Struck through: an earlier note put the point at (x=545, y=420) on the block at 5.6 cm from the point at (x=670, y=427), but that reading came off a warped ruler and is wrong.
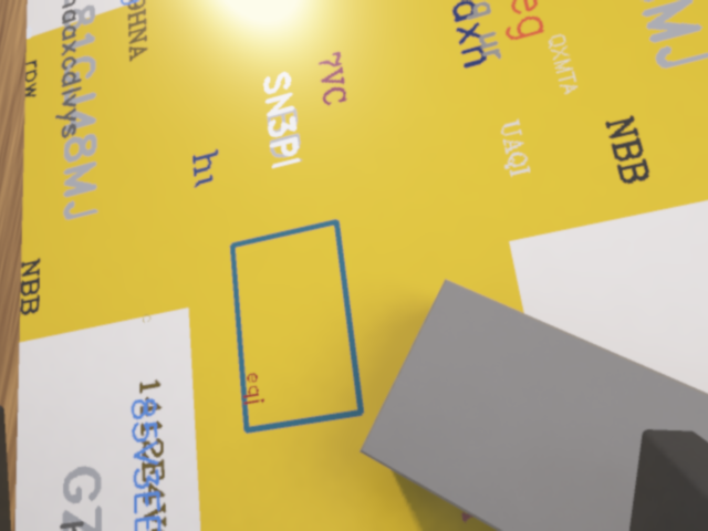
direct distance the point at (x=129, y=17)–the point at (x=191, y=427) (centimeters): 17.2
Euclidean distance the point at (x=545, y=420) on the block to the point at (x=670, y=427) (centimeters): 2.8
